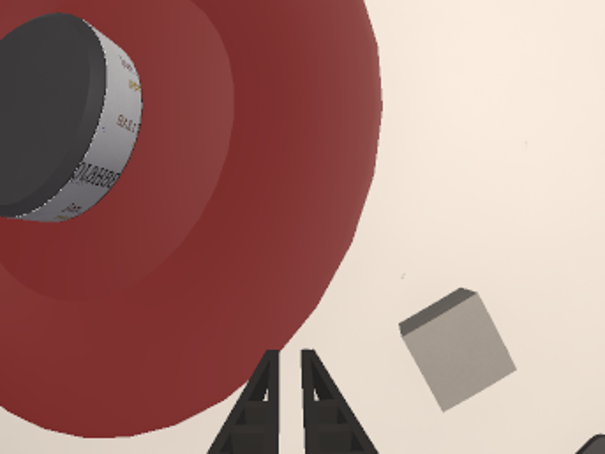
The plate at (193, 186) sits 16.5 cm from the camera.
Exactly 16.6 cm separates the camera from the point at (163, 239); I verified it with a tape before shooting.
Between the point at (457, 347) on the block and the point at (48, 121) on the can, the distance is 15.5 cm.
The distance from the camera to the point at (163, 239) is 16.6 cm.
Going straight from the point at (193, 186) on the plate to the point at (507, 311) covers 12.3 cm.
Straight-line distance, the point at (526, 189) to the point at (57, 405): 20.2 cm.
